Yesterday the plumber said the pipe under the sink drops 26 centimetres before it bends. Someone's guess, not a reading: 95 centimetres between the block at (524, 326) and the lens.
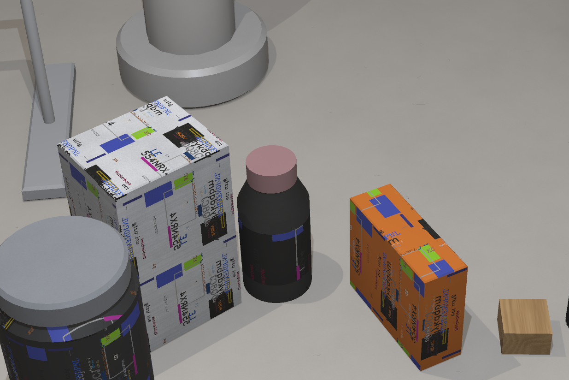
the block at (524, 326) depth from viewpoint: 71 centimetres
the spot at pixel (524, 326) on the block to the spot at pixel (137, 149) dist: 25 centimetres
